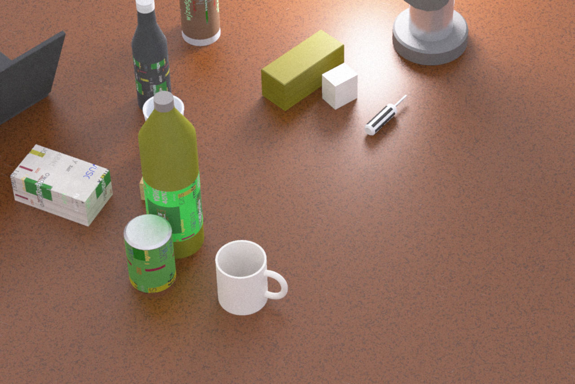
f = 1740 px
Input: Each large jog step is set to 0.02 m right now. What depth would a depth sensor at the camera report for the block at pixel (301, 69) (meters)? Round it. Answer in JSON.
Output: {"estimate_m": 3}
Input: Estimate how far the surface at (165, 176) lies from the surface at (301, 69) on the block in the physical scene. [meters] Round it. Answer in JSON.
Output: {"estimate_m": 0.4}
